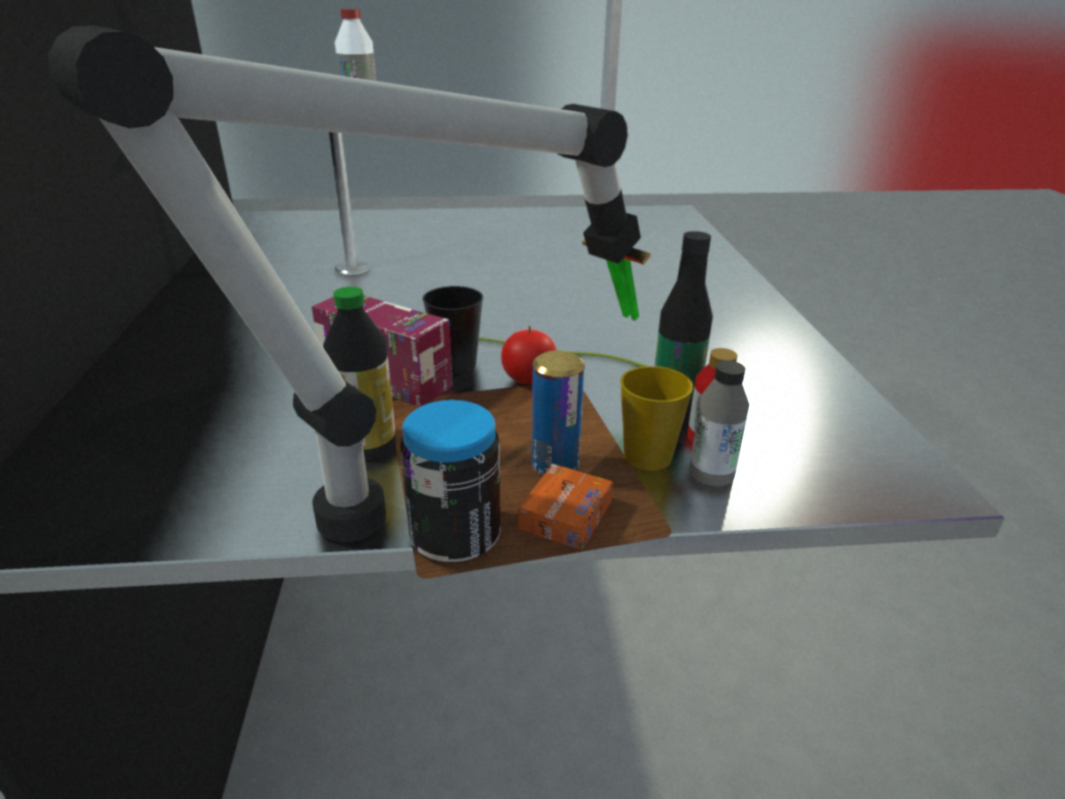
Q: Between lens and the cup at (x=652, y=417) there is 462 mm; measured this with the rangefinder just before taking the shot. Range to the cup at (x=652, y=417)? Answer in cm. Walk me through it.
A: Depth ≈ 46.2 cm, as given
Answer: 46.2 cm
